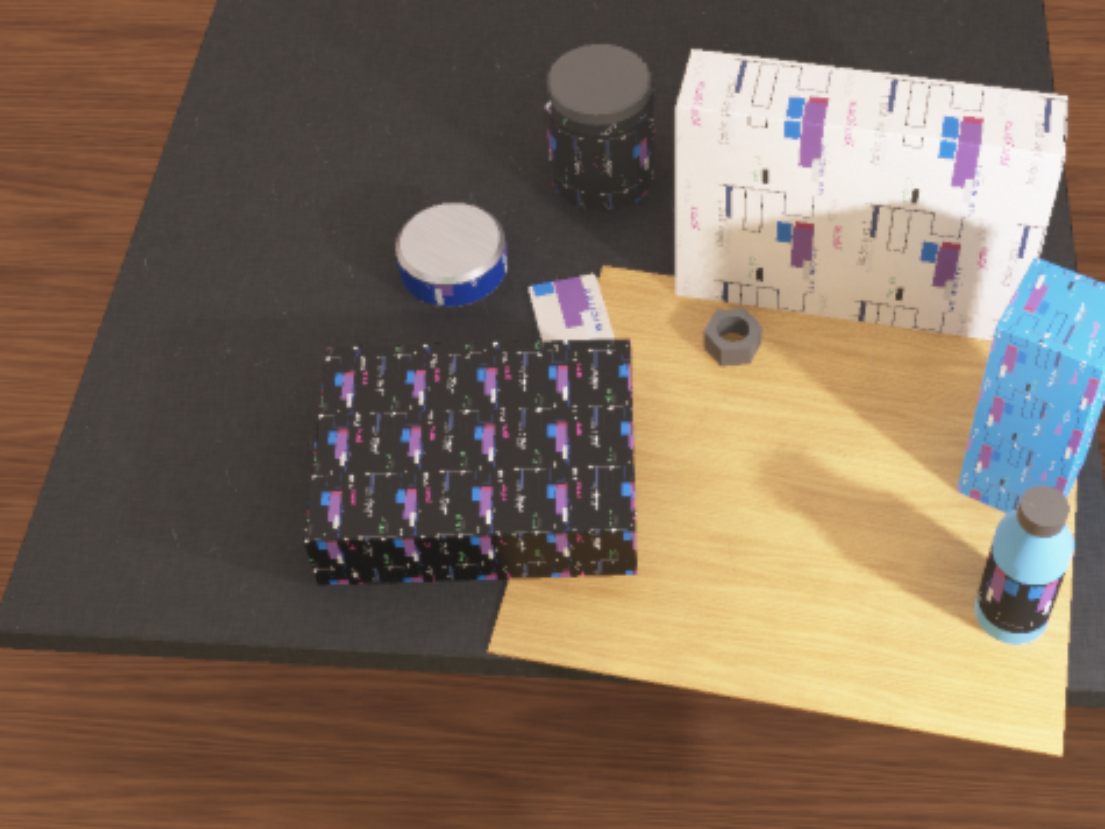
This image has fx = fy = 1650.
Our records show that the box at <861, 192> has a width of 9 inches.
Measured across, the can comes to 2.8 inches.
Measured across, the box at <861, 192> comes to 9 inches.
